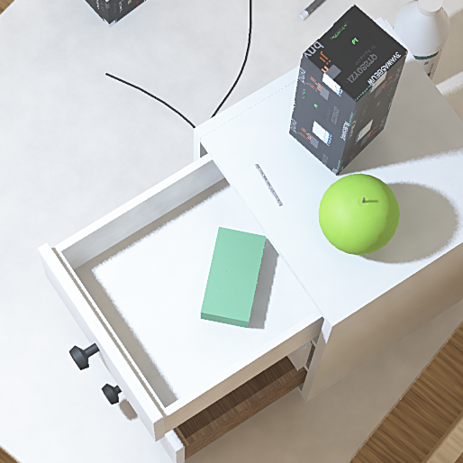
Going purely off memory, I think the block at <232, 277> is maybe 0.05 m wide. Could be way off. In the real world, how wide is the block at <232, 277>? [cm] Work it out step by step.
Distance ≈ 166.3 cm
Edges: (209, 272), (257, 282)
Apparent size = √((257 - 209)² + (282 - 272)²) = 49 px
Focal length ≈ 1520 px
Physical size = distance · apparent size / focal length = 166.3 · 49 / 1520 = 5.4 cm
